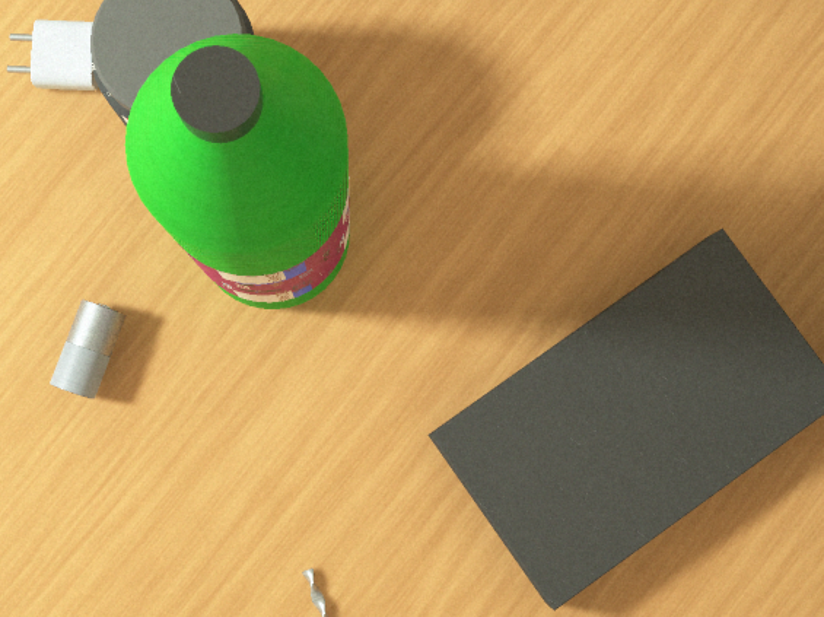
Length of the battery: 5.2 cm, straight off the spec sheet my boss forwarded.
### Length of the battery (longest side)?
5.2 cm

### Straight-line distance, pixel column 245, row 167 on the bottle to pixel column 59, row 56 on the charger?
32.1 cm

